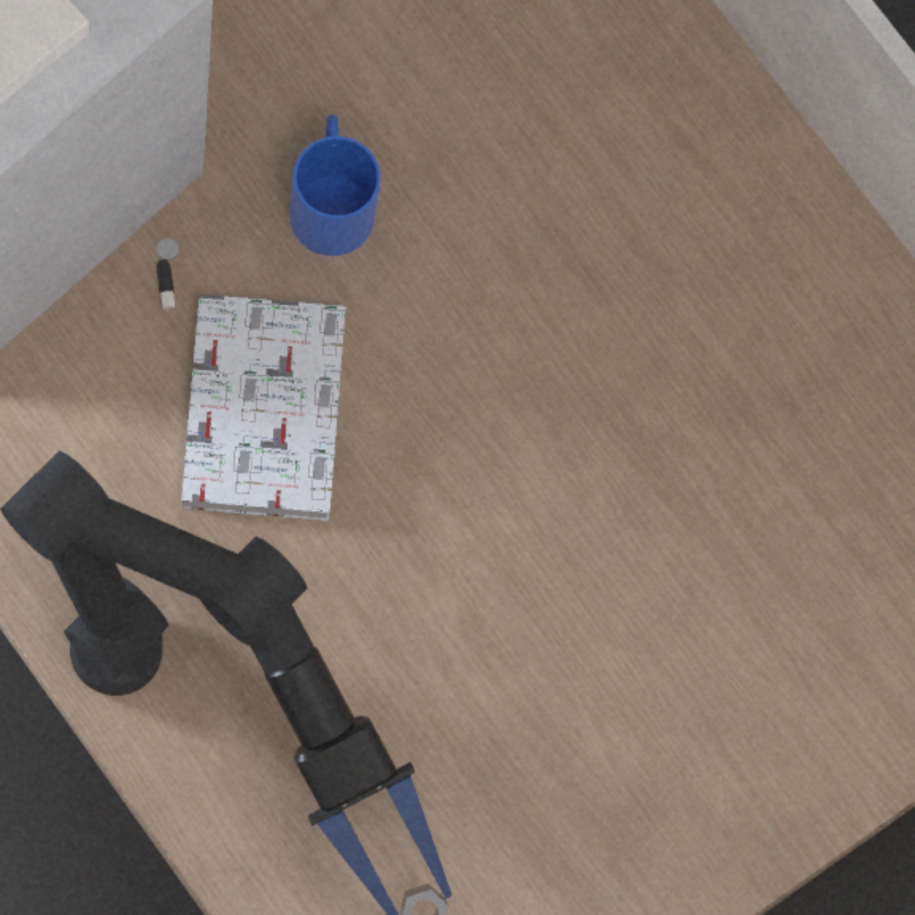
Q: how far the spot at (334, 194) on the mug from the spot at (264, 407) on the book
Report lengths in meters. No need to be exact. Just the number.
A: 0.2
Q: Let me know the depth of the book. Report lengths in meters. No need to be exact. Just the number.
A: 4.8
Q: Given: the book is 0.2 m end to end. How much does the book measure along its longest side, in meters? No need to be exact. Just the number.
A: 0.2
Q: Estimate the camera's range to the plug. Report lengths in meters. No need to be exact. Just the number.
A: 4.7
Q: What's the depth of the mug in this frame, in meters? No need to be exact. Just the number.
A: 4.7
